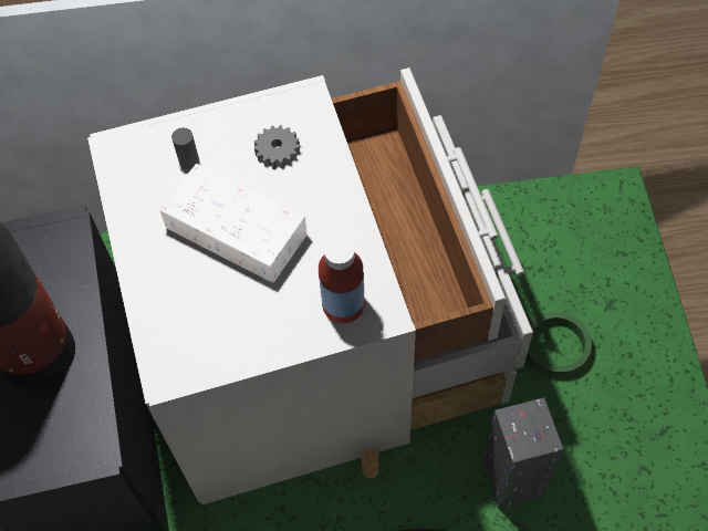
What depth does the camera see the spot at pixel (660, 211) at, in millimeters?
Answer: 2648
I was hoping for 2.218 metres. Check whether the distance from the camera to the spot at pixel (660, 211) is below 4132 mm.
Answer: Yep
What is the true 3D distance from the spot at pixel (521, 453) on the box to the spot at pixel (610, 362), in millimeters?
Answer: 321
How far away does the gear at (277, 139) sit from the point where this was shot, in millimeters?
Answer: 1272
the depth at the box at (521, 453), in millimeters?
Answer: 1267
